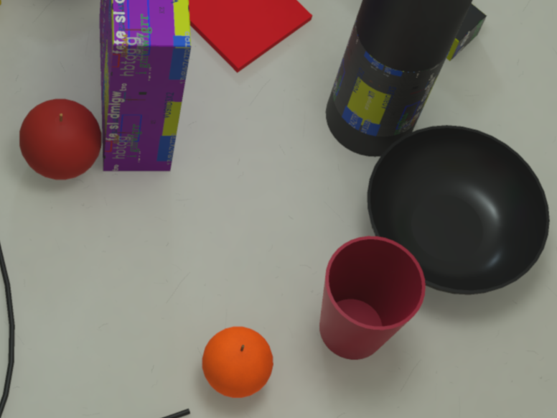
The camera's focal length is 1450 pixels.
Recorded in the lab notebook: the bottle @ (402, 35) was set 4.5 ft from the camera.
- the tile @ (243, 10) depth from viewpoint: 5.3 ft
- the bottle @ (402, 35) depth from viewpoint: 4.5 ft
